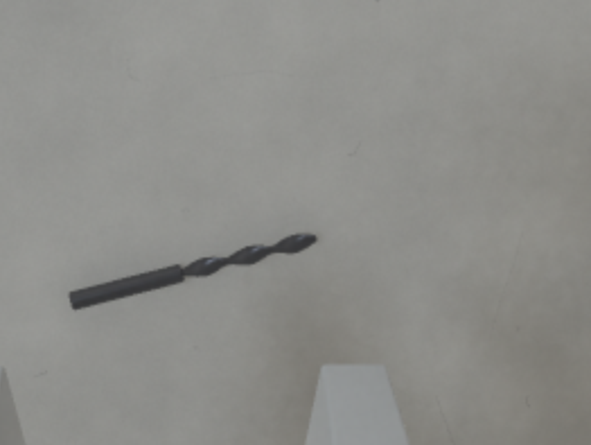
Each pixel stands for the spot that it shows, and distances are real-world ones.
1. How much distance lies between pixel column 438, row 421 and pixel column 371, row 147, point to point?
About 10.9 cm apart.
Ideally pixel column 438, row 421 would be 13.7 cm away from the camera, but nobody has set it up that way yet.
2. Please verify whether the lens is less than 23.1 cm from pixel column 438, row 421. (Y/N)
N
